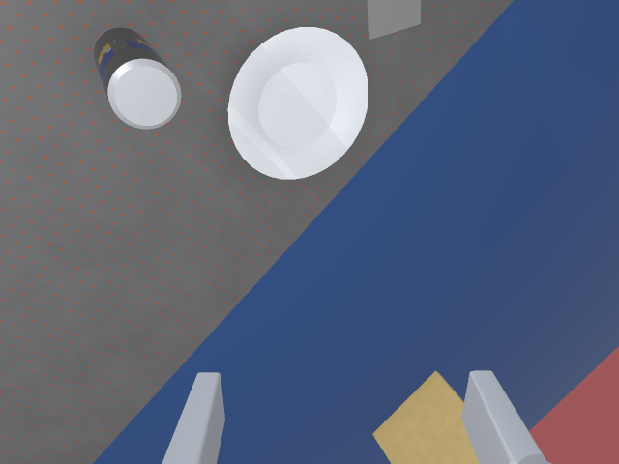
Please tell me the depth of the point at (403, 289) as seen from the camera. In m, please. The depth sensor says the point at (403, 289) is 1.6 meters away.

The stated value is 1.6 meters.

